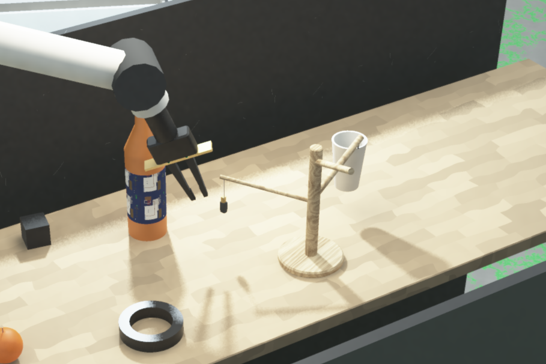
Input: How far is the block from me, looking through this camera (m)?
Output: 2.38
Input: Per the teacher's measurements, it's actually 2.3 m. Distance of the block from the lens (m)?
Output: 2.3
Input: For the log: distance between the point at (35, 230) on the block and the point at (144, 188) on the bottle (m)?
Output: 0.22
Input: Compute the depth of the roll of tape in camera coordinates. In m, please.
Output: 2.06
